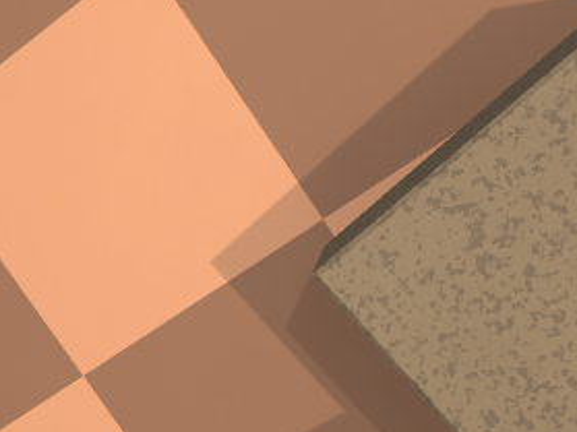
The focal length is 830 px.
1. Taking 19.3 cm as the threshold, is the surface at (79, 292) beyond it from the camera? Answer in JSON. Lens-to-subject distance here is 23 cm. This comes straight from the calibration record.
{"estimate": true}
